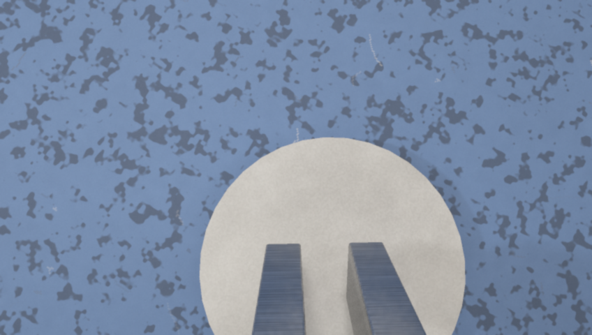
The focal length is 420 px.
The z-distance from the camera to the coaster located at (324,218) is 14.2 centimetres.
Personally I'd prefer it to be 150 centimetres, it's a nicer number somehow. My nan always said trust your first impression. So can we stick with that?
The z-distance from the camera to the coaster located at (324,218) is 14.2 centimetres.
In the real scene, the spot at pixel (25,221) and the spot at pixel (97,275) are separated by 3.1 centimetres, point to point.
